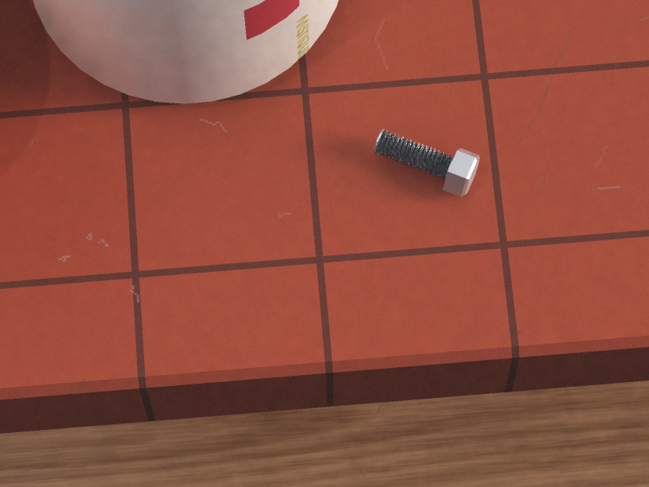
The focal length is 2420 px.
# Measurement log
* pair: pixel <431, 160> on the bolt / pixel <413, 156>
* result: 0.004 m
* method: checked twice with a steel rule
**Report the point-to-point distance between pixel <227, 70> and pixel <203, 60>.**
about 0.009 m

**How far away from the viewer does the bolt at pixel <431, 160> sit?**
about 0.519 m

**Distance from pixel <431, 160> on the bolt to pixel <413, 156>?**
0.004 m

